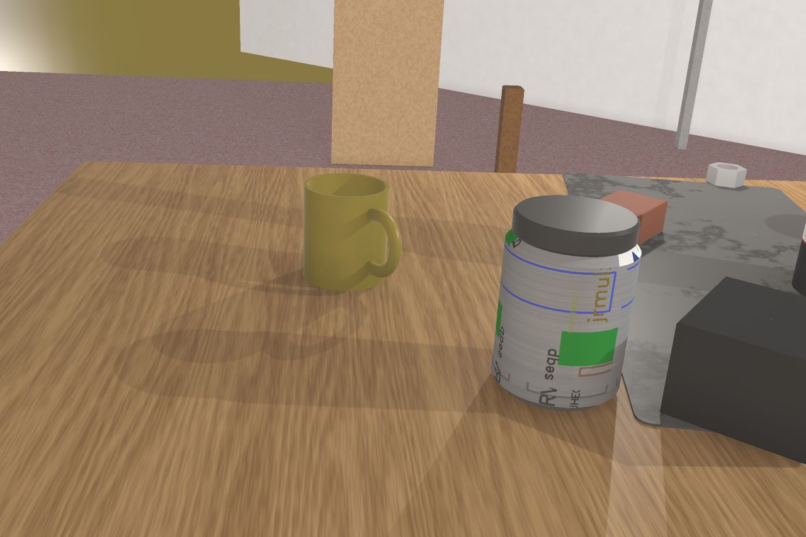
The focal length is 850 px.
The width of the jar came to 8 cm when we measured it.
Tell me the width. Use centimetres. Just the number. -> 8
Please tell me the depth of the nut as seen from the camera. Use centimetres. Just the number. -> 102
